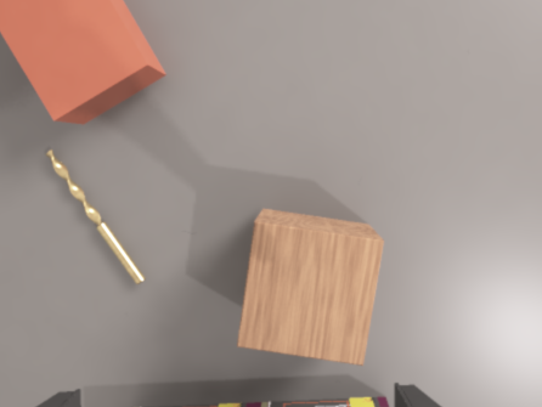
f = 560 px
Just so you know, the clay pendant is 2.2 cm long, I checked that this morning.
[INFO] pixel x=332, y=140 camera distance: 23.5 cm
